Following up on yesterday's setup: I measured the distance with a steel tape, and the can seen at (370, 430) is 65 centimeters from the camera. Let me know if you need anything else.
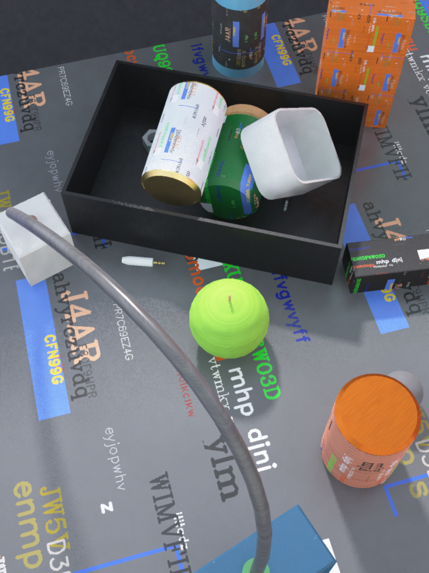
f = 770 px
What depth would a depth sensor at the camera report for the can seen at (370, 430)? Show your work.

Distance from the camera: about 65.0 cm (given)
No estimate is needed, so the answer is 65.0 cm.
